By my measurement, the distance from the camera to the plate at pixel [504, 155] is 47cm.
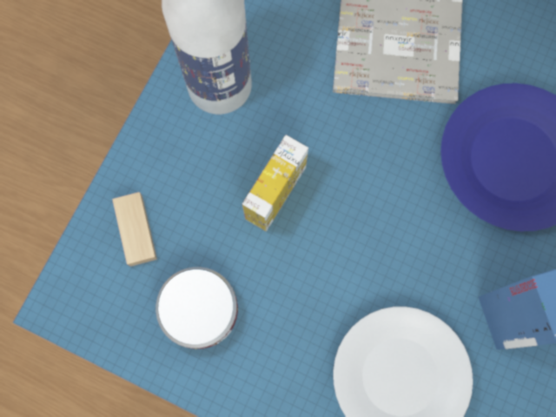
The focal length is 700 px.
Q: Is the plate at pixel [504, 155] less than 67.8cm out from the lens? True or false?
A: True.
